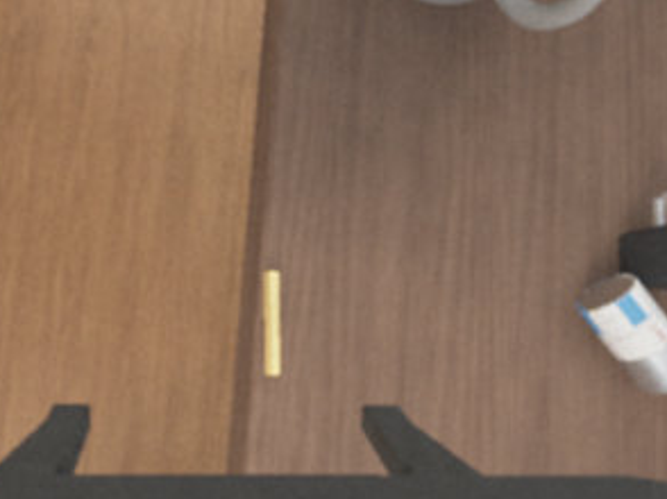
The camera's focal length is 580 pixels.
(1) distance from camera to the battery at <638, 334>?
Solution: Approximately 0.29 m.
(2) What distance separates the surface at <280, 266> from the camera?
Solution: Estimated at 0.247 m.
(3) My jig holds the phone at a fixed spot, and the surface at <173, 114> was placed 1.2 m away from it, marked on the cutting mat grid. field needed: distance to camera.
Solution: The answer is 1.2 m.
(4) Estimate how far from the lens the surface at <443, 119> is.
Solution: 0.302 m.
